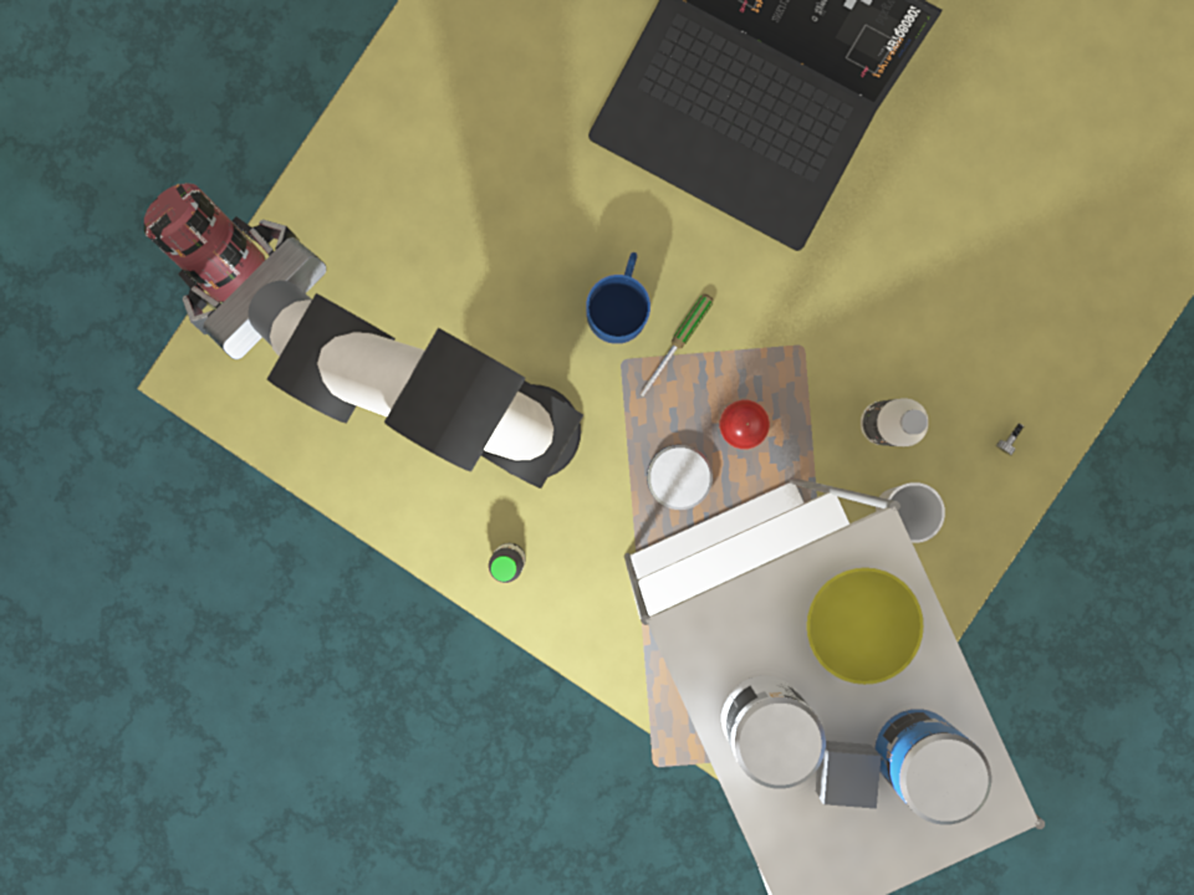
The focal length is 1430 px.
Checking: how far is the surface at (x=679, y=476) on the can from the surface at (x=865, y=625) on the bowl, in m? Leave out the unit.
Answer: 0.63
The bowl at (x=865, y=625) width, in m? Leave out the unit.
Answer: 0.1
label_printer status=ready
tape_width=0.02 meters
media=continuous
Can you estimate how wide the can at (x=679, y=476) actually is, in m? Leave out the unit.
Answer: 0.08
